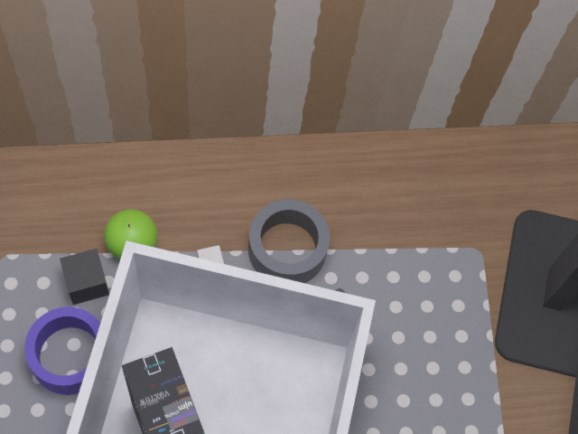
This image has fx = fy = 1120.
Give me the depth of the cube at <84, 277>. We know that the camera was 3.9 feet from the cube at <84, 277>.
3.9 feet.
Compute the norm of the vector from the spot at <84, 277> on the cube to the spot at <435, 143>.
1.5 feet.
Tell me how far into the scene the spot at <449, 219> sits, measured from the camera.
4.2 feet.
